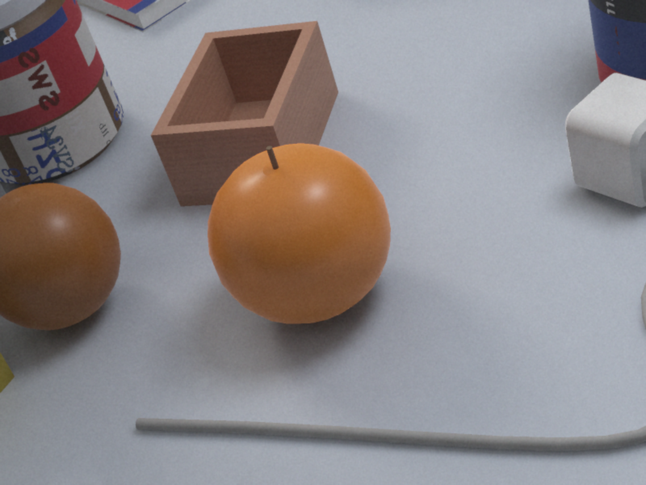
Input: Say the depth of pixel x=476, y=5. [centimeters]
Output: 70 cm
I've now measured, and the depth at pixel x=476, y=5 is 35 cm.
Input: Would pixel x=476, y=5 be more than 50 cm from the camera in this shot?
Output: No
